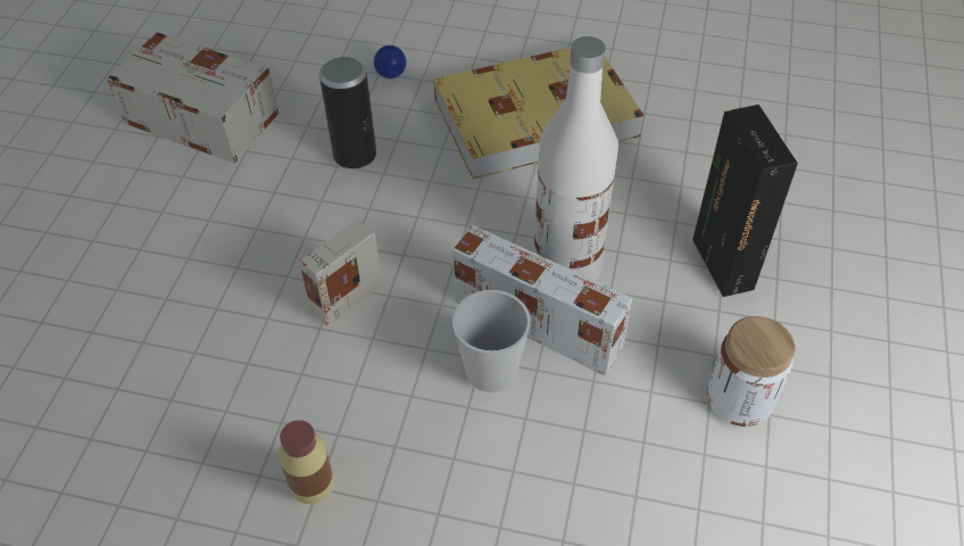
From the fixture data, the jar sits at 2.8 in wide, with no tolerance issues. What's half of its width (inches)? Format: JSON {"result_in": 1.4}
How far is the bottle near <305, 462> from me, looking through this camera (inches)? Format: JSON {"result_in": 38.1}
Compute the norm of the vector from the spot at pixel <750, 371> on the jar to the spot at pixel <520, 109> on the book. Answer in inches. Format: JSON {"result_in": 20.6}
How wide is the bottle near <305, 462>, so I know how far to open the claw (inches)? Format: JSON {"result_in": 1.7}
